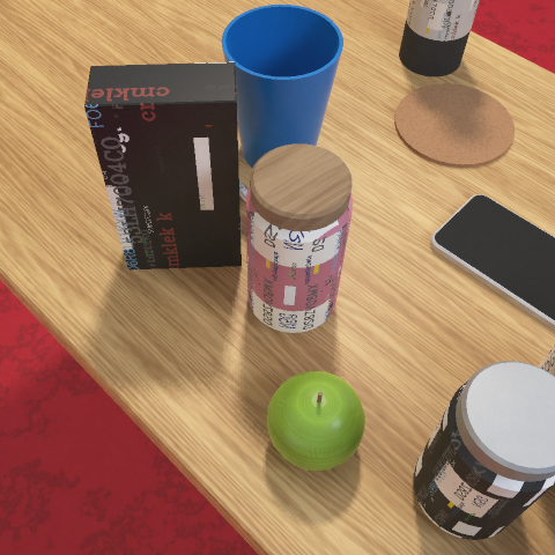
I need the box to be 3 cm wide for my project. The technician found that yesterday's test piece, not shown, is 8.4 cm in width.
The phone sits 50 cm from the camera.
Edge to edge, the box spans 9 cm.
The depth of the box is 42 cm.
